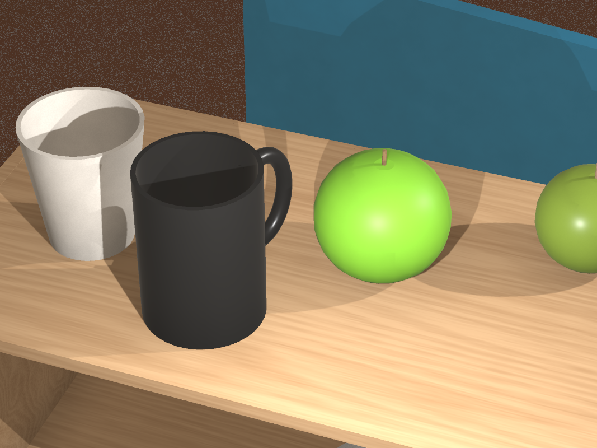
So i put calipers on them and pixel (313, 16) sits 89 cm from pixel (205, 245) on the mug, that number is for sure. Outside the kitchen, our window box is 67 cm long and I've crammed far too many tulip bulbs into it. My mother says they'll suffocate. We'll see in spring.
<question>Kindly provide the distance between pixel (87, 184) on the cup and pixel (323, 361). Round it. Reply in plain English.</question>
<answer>17 cm</answer>
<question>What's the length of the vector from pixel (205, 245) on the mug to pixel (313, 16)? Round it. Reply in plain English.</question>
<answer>It comes to 89 cm.</answer>
